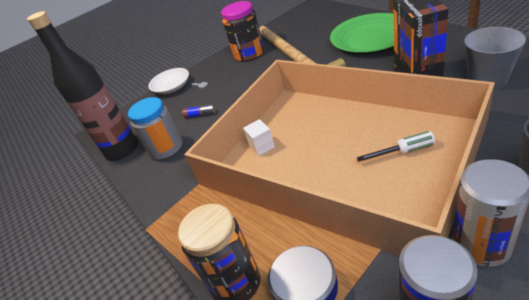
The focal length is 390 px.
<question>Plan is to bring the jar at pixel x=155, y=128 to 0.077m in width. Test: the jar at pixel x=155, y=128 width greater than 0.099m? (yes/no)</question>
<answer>No.</answer>
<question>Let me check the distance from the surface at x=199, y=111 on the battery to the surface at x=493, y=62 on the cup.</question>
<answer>Roughly 0.563m.</answer>
